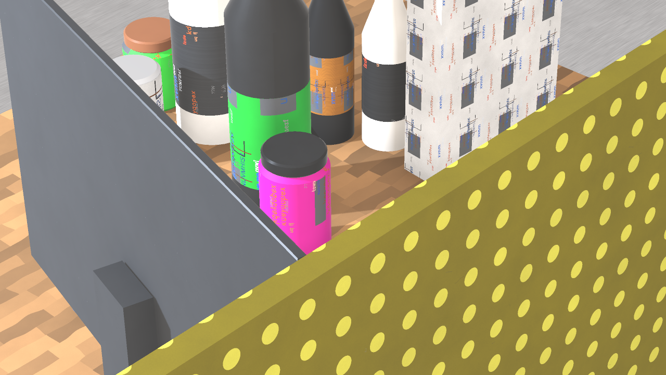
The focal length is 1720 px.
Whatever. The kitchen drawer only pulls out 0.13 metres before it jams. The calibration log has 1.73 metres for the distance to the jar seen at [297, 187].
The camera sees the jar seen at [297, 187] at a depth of 1.73 metres.
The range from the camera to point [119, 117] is 1.25 metres.
